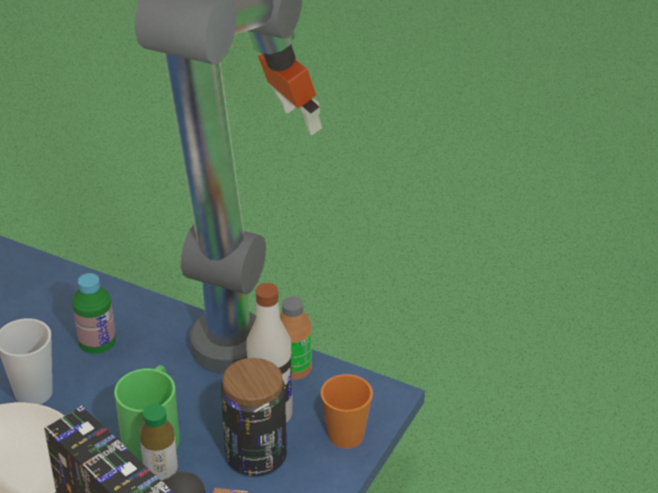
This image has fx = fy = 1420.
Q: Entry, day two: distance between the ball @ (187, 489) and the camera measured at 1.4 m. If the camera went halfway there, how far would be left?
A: 0.7 m.
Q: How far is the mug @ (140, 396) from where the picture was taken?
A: Approx. 1.5 m.
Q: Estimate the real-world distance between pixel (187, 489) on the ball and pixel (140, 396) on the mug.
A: Approx. 0.14 m.
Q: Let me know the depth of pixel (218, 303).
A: Approx. 1.54 m.
